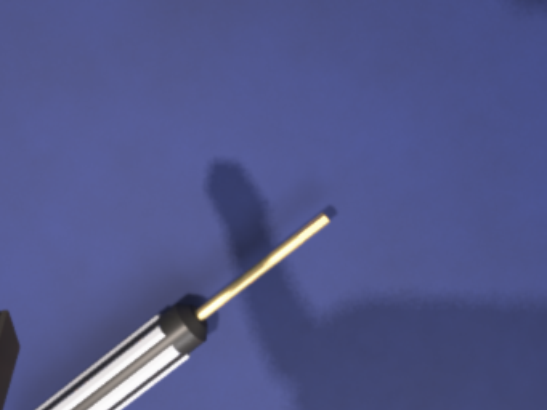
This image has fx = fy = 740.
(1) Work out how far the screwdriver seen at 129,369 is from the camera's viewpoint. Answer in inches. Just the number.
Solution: 8.8
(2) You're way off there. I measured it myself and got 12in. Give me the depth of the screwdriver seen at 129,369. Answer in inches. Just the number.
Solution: 12
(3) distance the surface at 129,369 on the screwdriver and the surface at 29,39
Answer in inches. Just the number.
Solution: 5.6
